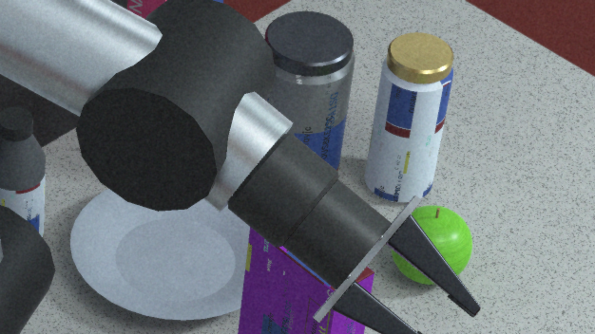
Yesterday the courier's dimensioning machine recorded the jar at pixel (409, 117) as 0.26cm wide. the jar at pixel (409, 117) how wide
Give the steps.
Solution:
0.26cm can't be right, so I'll go by the picture.
Depth: about 196.9 cm
Endpoints: (374, 111), (443, 124)
Apparent size = sqrt((443 - 374)^2 + (124 - 111)^2) = 70 px
Focal length: about 2240 px
Actual size = depth * apparent size / focal length = 196.9 * 70 / 2240 = 6.2 cm
